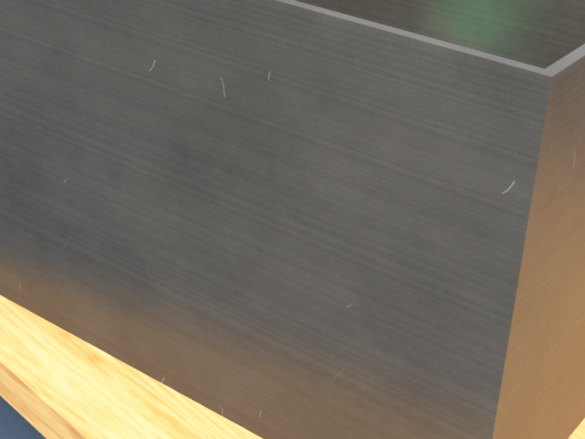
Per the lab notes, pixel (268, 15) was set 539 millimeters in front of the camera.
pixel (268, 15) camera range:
539 millimeters
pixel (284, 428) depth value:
655 millimeters
